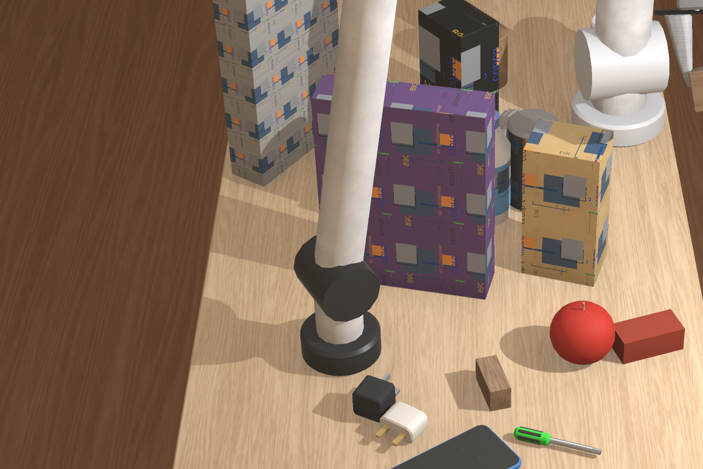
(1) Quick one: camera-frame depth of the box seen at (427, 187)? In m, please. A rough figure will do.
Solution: About 2 m
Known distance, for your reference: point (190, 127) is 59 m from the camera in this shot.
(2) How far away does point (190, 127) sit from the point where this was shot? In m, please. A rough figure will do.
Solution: That 59 m doesn't fit this picture. I'd estimate 3.8 m.
